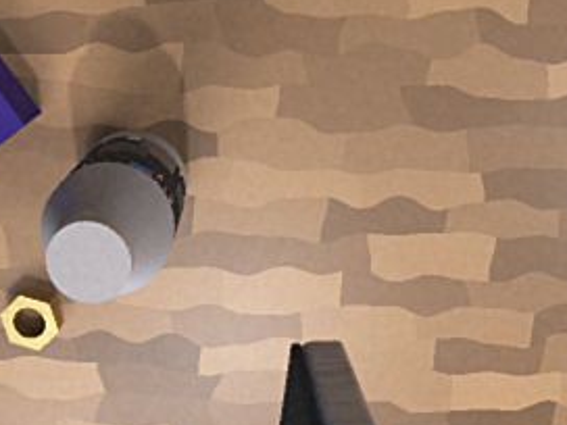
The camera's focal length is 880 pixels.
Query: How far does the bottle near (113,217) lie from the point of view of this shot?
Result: Around 12 inches
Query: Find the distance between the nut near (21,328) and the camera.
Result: Around 17 inches
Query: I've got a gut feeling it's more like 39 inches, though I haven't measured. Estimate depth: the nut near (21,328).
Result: Around 17 inches
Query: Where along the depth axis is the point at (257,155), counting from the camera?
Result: Around 16 inches
